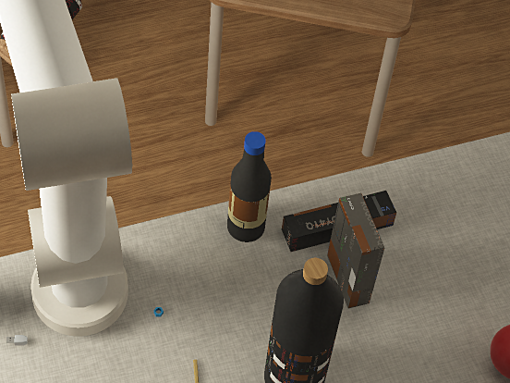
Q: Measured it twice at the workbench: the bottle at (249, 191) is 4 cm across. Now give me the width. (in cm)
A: 4 cm
